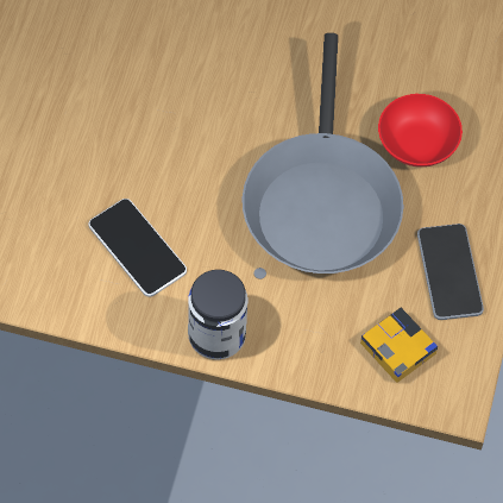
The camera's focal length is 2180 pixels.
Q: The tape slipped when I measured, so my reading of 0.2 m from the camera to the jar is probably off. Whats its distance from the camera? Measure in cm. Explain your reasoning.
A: Real size ~ 8.2 cm
Edges: (188, 314), (246, 314)
Apparent size = 246 - 188 = 58 px
Distance = focal length * real size / apparent size = 2180 * 8.2 / 58 = 308.2 cm
